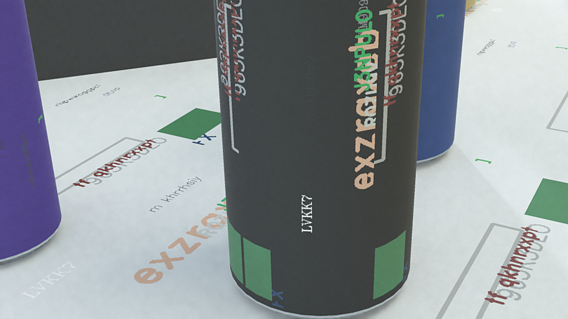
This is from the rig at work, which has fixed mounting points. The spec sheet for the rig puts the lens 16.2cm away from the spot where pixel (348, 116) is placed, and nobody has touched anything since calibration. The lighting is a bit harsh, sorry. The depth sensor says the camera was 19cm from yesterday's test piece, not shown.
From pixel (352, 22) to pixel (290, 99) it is 2.1cm.
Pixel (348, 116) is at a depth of 16.2cm.
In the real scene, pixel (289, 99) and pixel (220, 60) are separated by 2.2cm, point to point.
